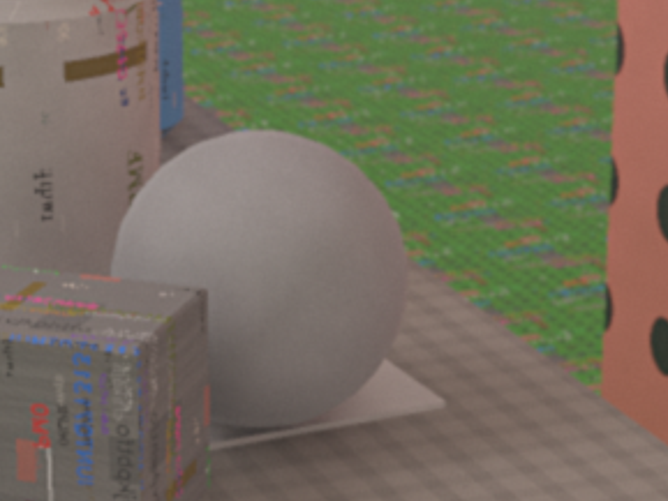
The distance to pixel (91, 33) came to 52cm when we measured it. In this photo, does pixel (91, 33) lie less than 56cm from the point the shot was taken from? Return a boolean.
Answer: true
